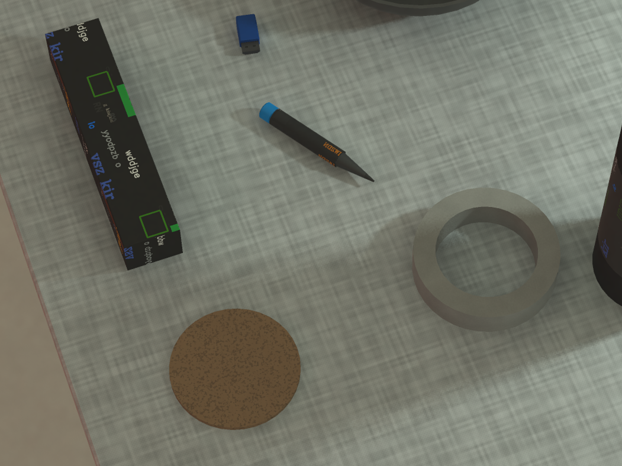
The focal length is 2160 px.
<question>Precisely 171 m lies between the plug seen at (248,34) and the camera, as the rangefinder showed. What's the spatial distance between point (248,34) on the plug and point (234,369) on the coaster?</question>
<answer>about 29 cm</answer>
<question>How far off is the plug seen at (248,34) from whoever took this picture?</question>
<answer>It looks closer to 171 cm, so I'd double-check that 171 m.</answer>
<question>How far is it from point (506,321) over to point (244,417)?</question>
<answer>about 20 cm</answer>
